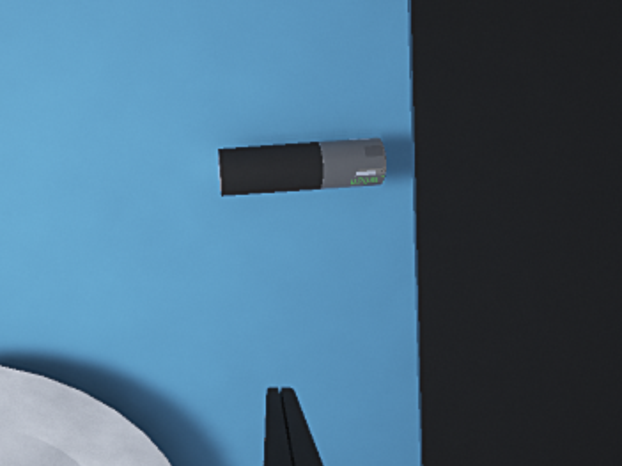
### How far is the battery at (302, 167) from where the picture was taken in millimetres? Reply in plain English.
225 mm from the camera.

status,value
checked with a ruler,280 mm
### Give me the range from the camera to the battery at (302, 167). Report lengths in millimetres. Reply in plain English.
Based on your figure, 280 mm.

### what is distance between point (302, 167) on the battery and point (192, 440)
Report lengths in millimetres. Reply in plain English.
I get 225 mm.

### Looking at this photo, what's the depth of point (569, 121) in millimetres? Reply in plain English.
1620 mm.

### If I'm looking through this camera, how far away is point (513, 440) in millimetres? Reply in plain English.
That's 2129 mm.

